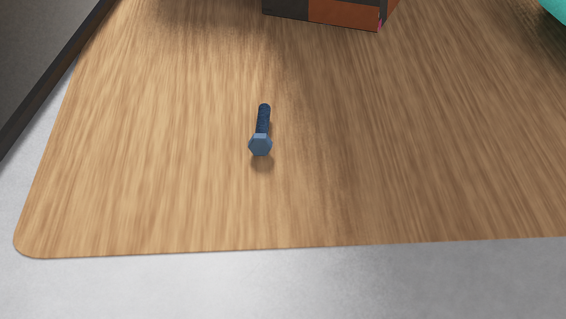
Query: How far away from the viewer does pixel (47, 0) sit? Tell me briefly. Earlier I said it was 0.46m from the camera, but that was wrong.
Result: The camera sees pixel (47, 0) at a depth of 0.375m.
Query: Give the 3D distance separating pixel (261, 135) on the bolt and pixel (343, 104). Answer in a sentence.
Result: Between pixel (261, 135) on the bolt and pixel (343, 104), the distance is 0.048m.
